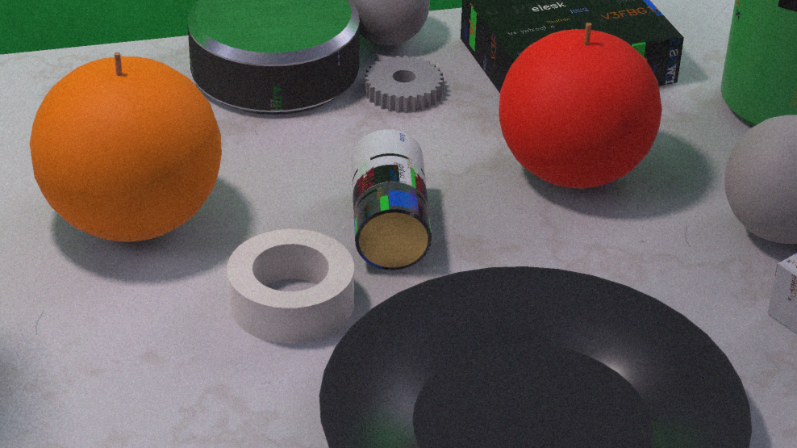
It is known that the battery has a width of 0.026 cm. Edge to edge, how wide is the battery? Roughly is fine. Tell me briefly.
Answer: It looks closer to 3 cm, so I'd double-check that 0.026 cm.
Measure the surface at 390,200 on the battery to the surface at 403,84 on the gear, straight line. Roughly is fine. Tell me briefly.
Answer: It comes to 13 cm.
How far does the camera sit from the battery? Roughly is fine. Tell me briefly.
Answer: Roughly 72 cm from the viewpoint.
